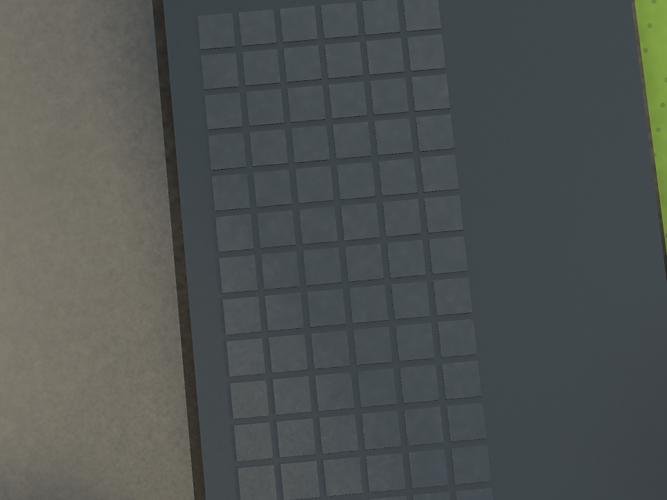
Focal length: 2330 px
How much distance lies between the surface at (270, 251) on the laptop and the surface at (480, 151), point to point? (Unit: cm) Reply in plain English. That's roughly 10.6 centimetres.
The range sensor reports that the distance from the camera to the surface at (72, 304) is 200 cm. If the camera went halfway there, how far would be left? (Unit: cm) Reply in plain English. It works out to 100 centimetres.
